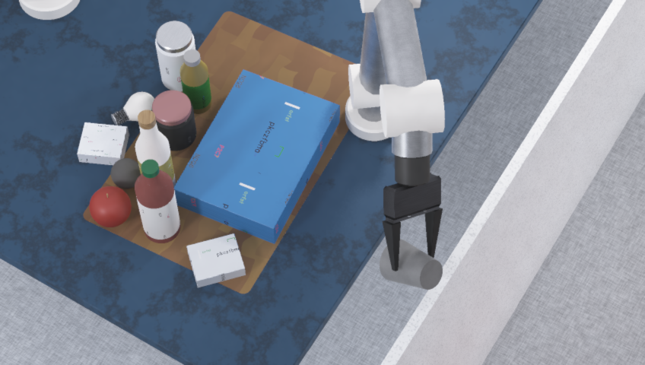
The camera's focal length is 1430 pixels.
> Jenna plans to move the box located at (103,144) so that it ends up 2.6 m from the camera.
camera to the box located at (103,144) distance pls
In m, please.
2.66
